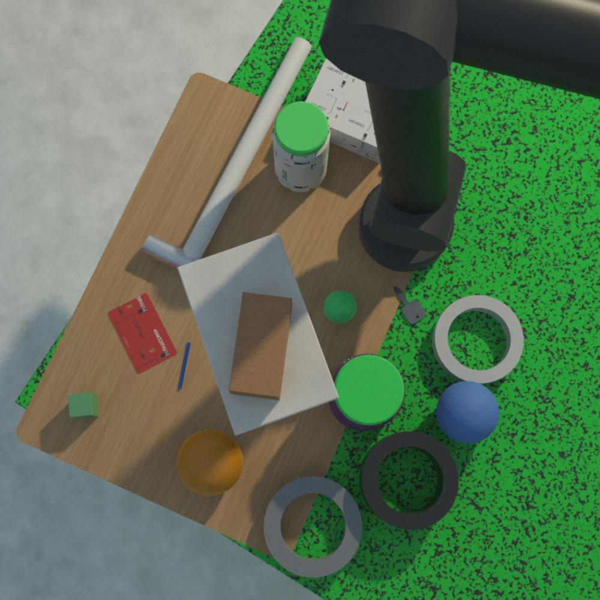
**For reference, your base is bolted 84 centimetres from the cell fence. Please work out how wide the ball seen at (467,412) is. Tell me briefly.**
The ball seen at (467,412): about 7.1 centimetres.

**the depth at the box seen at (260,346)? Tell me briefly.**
82.1 centimetres.

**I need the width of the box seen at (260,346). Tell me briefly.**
roughly 4.6 centimetres

